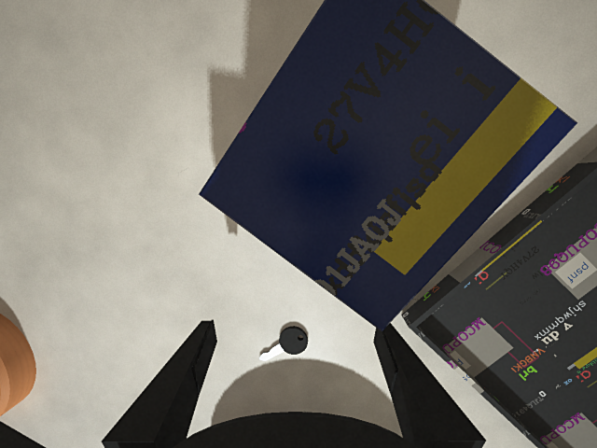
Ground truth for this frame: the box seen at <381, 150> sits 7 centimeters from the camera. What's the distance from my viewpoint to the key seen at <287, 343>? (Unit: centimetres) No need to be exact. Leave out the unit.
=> 19
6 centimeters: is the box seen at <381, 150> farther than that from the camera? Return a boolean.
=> True
